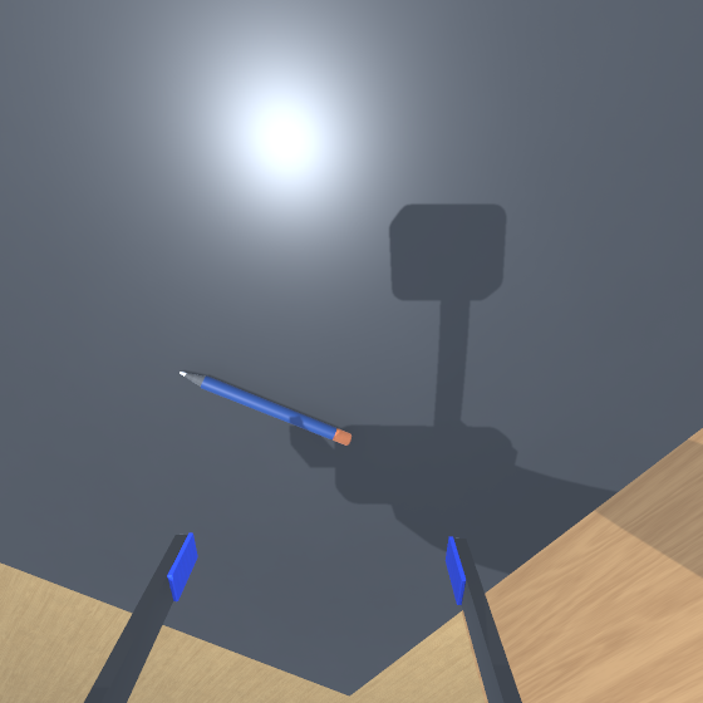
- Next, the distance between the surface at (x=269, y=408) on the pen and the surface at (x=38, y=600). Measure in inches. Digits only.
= 86.2
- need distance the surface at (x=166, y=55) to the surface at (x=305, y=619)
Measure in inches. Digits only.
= 17.5
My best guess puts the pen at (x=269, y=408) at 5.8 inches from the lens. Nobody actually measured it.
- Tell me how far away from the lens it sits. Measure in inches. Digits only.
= 9.7
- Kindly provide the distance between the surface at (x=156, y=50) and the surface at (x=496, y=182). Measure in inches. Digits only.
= 7.2
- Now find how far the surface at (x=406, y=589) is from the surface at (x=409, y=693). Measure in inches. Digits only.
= 87.9
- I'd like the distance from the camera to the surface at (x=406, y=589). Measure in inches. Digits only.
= 13.1
